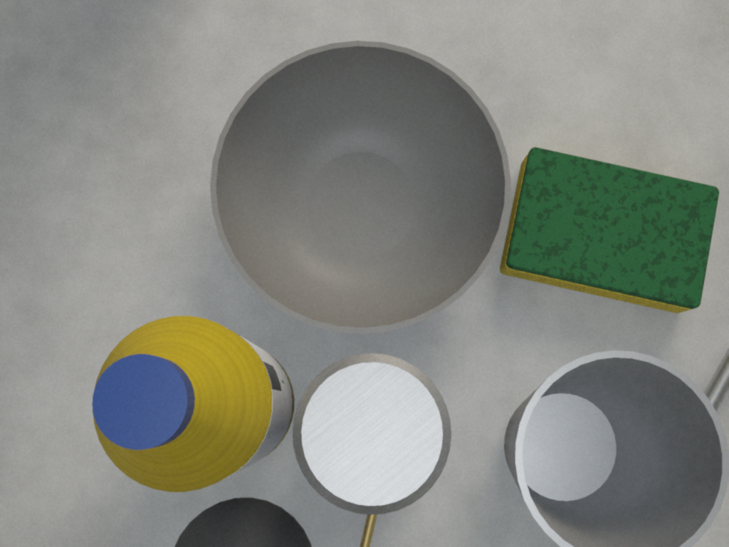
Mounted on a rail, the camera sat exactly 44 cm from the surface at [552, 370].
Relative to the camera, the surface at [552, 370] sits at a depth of 44 cm.
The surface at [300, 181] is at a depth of 44.9 cm.
